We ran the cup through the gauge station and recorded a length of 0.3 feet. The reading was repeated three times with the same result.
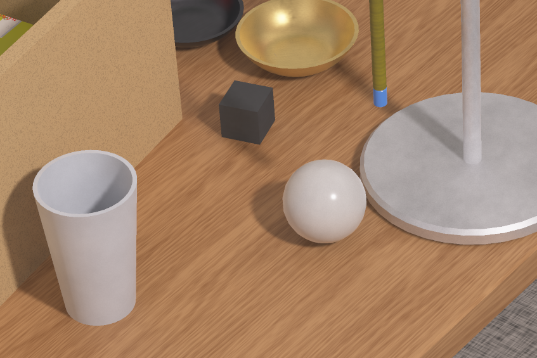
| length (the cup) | 0.3 feet |
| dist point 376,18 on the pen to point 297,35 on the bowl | 0.8 feet |
